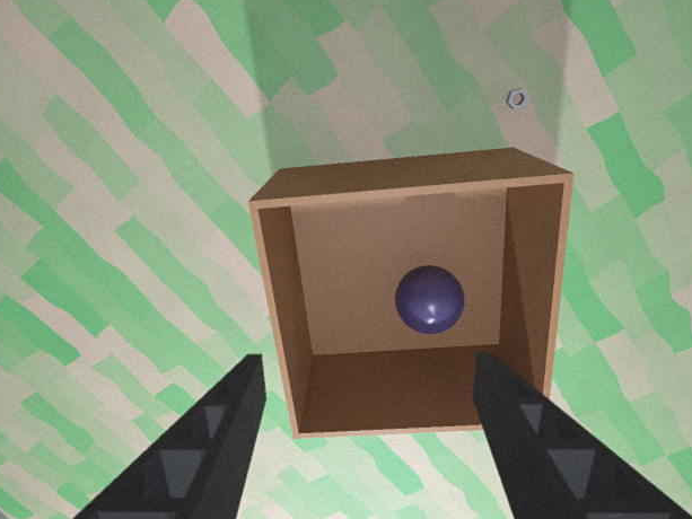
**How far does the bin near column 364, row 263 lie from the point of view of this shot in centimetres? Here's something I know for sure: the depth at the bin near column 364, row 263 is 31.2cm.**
31.2

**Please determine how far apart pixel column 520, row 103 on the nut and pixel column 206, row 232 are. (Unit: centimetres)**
23.2

